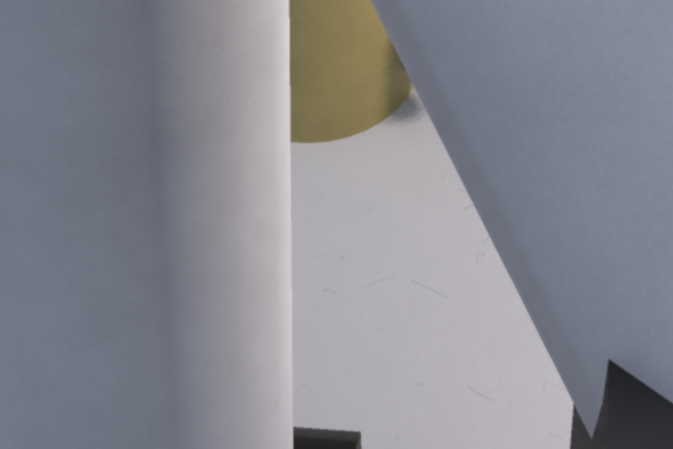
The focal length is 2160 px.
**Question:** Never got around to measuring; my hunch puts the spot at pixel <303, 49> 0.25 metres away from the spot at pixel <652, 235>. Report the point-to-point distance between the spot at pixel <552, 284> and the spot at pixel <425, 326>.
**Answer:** 0.395 metres.

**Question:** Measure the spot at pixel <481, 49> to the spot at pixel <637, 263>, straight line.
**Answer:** 0.035 metres.

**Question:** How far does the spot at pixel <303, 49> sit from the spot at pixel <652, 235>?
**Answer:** 0.417 metres.

